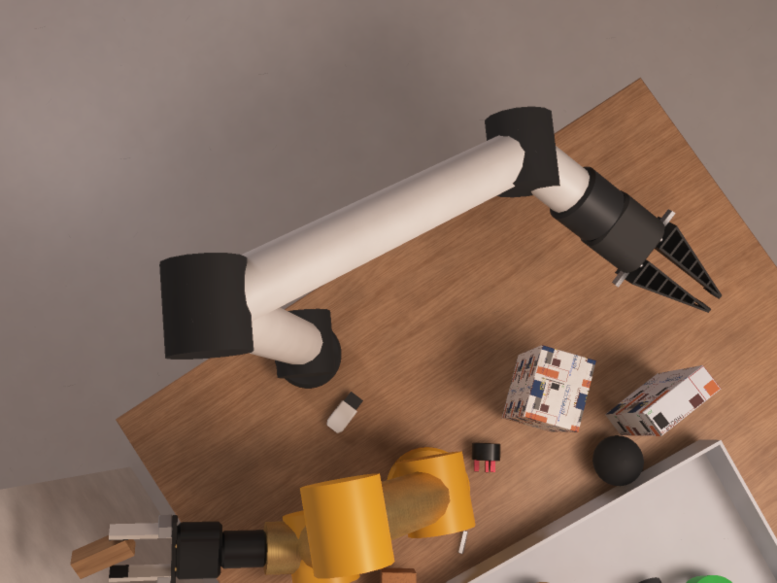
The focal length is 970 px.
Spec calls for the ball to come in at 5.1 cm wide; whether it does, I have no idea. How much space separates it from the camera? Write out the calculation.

Real size ≈ 6.5 cm
Edges: (592, 460), (643, 460)
Size in pixels = 643 − 592 = 51 px
Depth = focal length × real size ÷ size in pixels = 970 × 6.5 ÷ 51 = 123.6 cm
